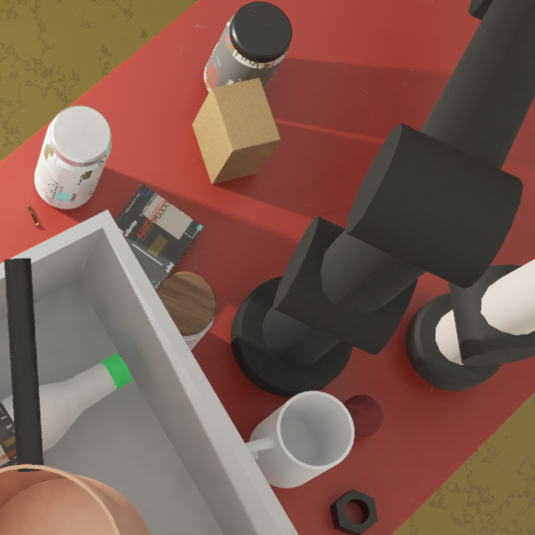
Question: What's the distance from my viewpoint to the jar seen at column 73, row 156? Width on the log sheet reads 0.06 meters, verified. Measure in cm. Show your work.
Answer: Actual span ≈ 6.0 cm (from the question)
Endpoints: (42, 146), (103, 167)
Apparent span = √((103 - 42)² + (167 - 146)²) = 65 px
Focal length ≈ 1520 px
Depth = focal length × actual span / apparent span = 1520 × 6.0 / 65 = 140.3 cm
